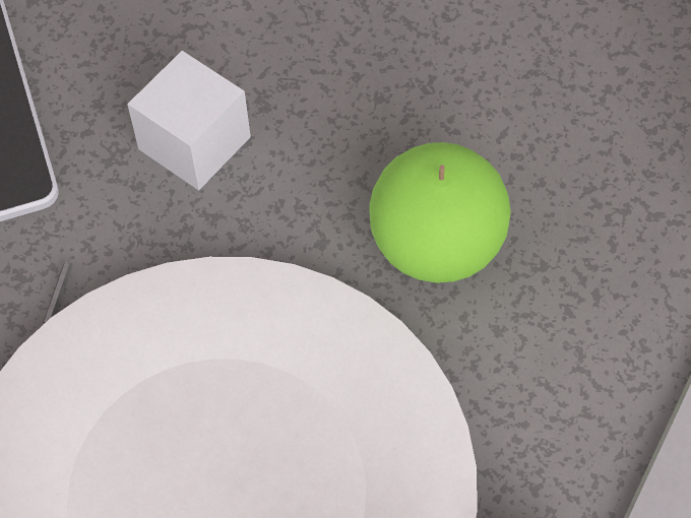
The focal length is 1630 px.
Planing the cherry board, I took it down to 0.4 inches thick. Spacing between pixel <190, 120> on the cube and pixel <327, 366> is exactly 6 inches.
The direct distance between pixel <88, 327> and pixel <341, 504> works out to 6 inches.
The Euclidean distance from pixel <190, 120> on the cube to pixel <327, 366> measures 6 inches.
